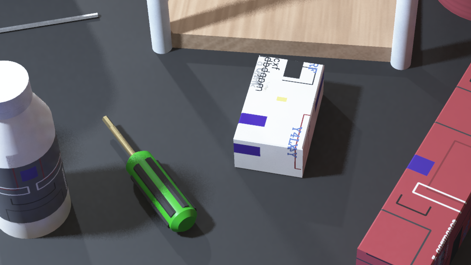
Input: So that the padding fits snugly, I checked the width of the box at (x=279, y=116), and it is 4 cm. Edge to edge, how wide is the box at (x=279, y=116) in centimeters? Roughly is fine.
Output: 4 cm
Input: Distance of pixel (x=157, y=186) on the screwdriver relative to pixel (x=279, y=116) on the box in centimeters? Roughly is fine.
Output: roughly 8 cm
